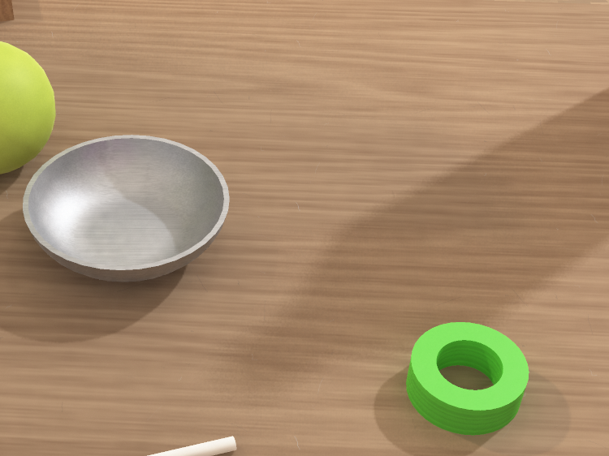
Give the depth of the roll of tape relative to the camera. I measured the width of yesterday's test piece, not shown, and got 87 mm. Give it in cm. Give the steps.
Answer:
Physical size: about 5.4 cm
Edges: (410, 361), (522, 395)
Apparent size = sqrt((522 - 410)^2 + (395 - 361)^2) = 117 px
Focal length: about 1120 px
Distance = focal length * physical size / apparent size = 1120 * 5.4 / 117 = 51.7 cm
